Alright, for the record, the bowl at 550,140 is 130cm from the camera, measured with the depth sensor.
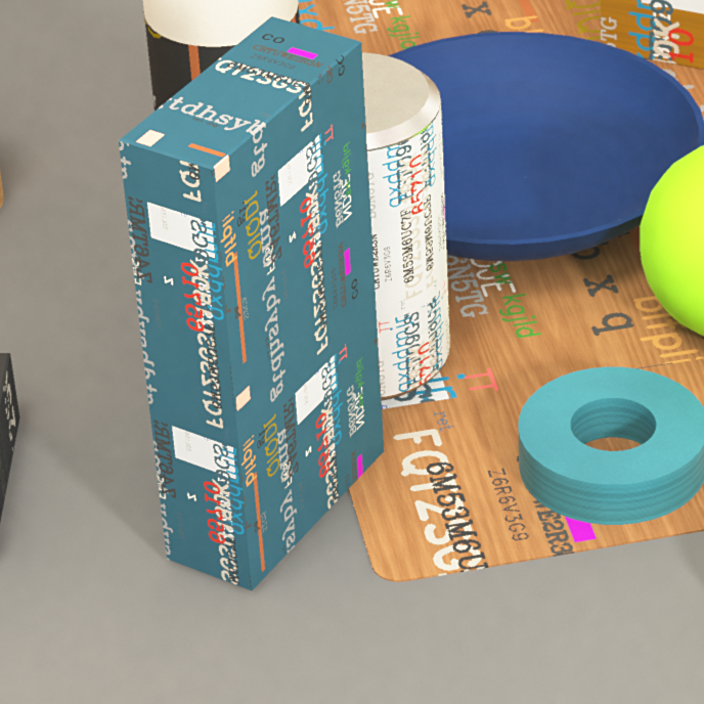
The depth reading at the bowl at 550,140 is 130cm.
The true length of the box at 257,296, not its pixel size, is 20cm.
